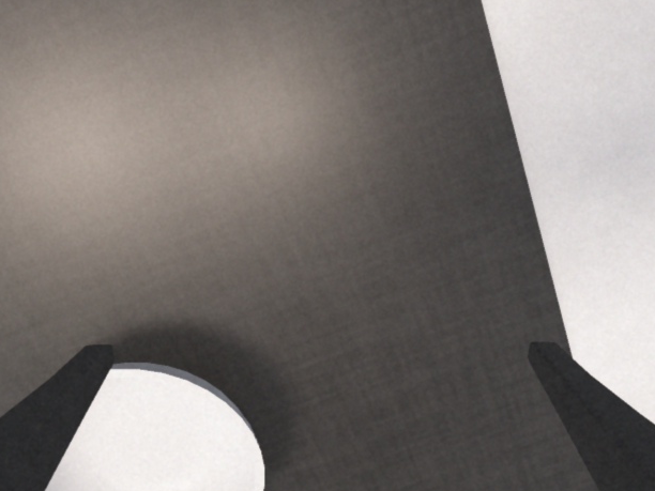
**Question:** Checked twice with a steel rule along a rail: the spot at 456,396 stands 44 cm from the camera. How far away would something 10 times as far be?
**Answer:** 440 cm

